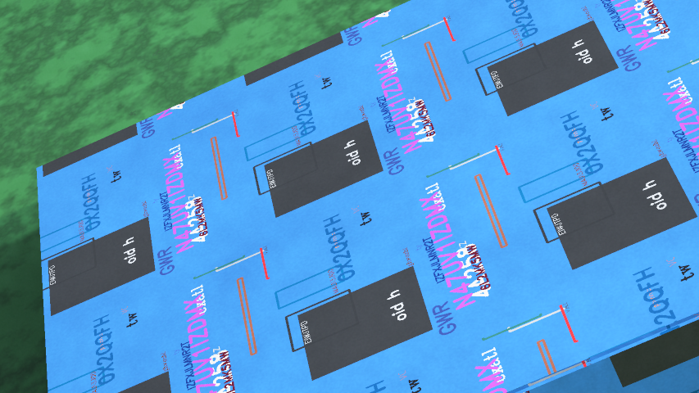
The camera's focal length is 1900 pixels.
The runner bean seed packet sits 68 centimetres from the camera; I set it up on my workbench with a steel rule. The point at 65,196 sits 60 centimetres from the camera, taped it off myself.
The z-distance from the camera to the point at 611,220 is 49.1 centimetres.
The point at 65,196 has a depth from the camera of 60 centimetres.
